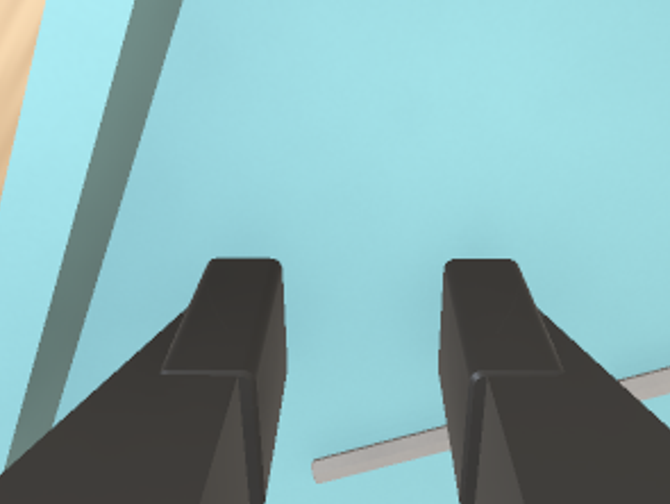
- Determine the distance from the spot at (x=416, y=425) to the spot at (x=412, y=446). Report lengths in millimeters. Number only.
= 4
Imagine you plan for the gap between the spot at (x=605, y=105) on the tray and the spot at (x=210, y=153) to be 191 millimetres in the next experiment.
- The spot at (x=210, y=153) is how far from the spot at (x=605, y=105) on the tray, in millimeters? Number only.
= 52
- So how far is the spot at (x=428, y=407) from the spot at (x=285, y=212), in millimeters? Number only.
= 40
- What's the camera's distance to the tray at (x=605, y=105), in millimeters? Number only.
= 90
